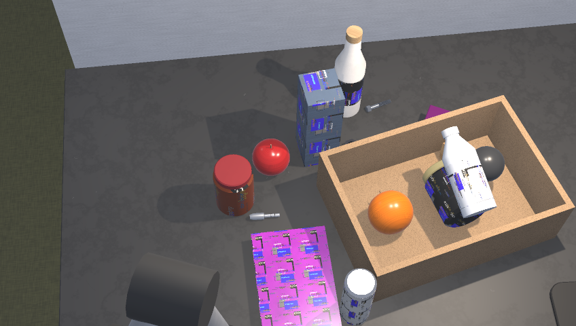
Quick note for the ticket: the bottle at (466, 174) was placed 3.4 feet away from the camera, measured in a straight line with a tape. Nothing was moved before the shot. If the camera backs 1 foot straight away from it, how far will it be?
4.4 feet
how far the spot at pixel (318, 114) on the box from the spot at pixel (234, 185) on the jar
0.5 feet
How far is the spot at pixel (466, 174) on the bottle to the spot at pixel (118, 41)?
2.1 feet
